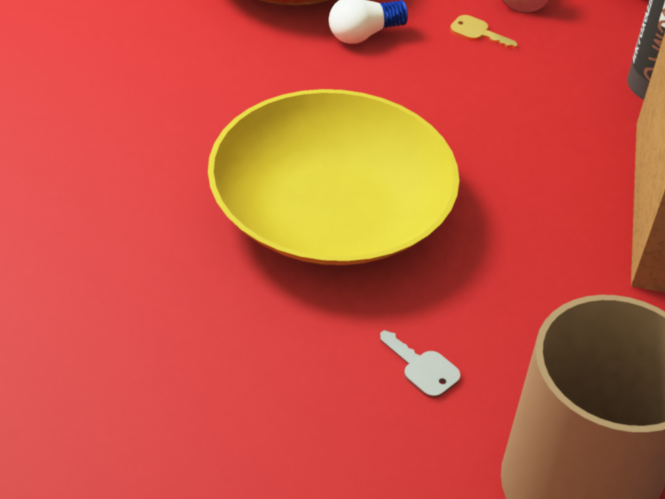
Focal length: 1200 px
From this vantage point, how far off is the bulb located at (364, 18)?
Roughly 77.5 cm

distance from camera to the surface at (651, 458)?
Roughly 49.2 cm

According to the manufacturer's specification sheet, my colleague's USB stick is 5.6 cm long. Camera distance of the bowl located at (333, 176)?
Roughly 70 cm

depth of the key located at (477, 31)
Roughly 80.7 cm

